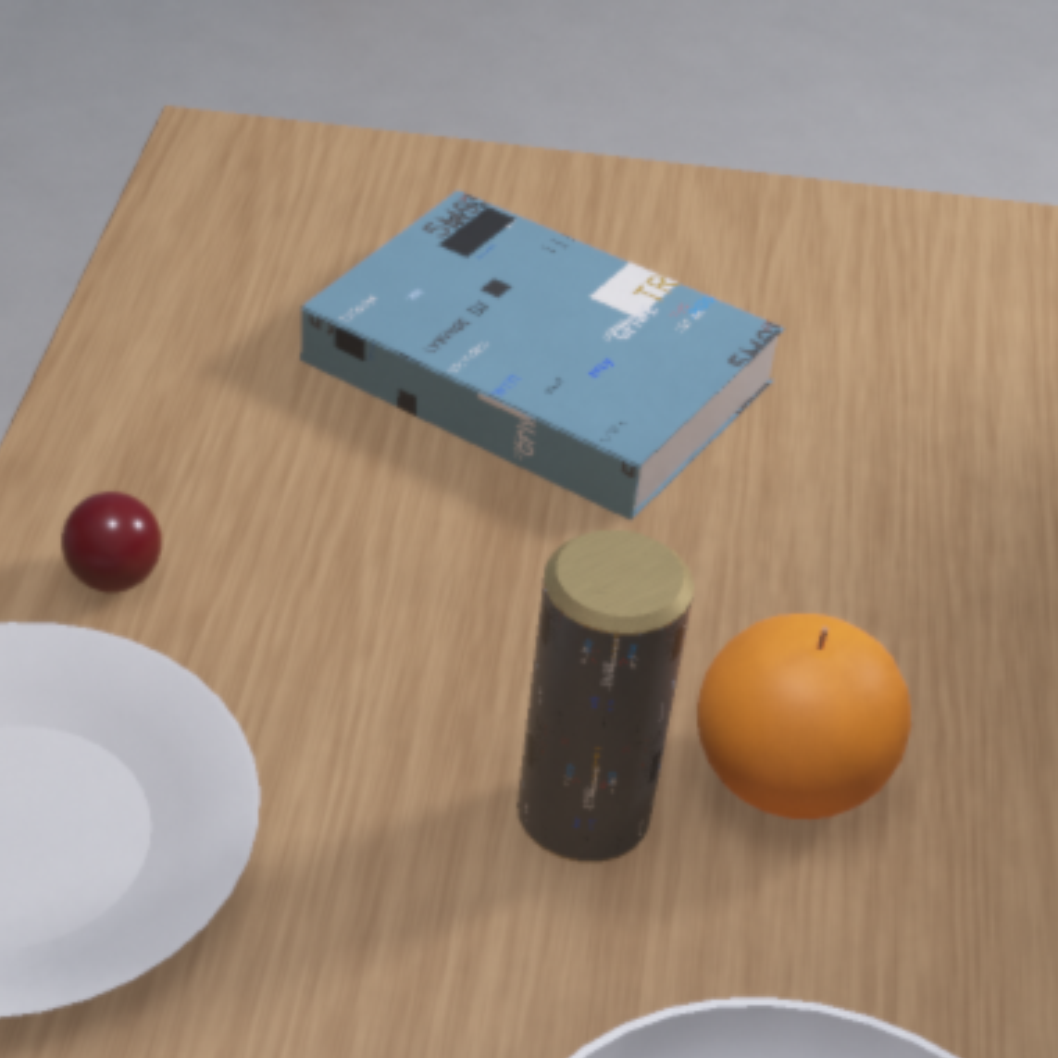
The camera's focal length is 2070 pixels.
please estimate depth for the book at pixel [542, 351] Maybe 0.99 metres.
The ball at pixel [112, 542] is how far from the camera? 0.89 metres, roughly.
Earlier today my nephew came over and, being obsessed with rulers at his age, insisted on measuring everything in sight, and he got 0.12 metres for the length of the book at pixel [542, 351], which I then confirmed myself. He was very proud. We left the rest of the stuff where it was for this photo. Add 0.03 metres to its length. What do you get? That would be 0.15 metres.
